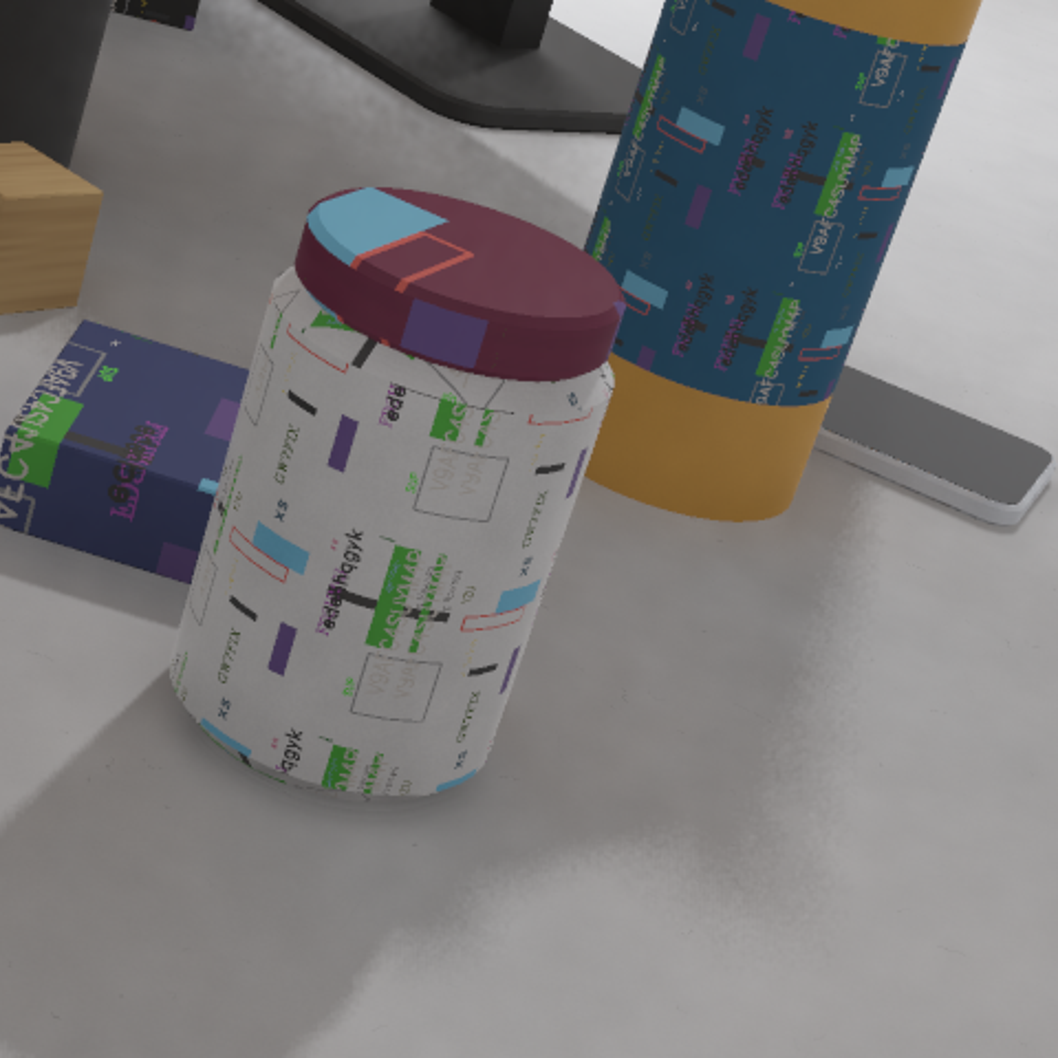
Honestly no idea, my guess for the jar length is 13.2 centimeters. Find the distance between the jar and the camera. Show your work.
True size ≈ 13.8 cm
Edge pixels: (293, 786), (486, 209)
Size in the image = √((486 - 293)² + (786 - 209)²) = 608 px
Focal length ≈ 2590 px
Distance from the camera = focal length × true size / size in the image = 2590 × 13.8 / 608 = 58.8 cm
